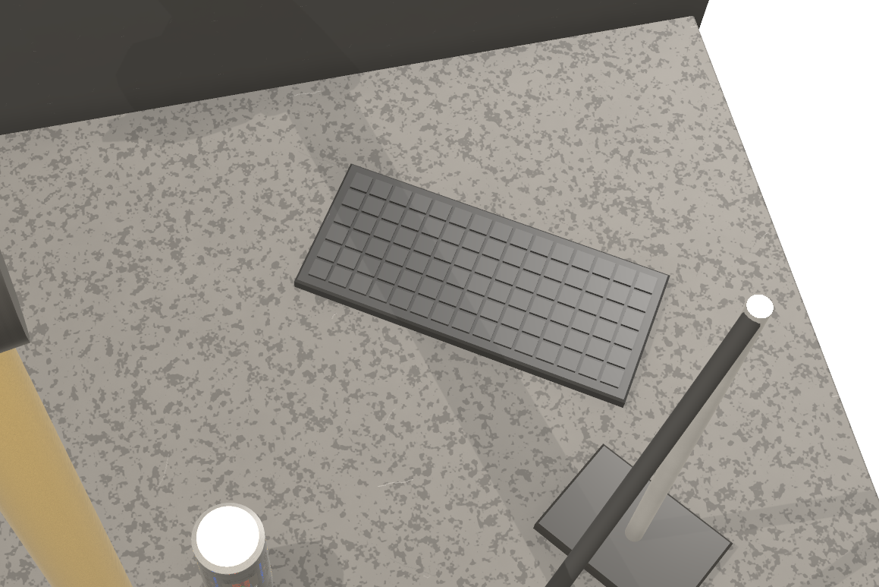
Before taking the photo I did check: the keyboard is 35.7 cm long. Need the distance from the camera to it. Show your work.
Actual size = 35.7 cm (your figure)
Endpoints: (322, 222), (646, 341)
Apparent size = √((646 - 322)² + (341 - 222)²) = 345 px
Focal length ≈ 1480 px
Depth = focal length × actual size / apparent size = 1480 × 35.7 / 345 = 153.1 cm
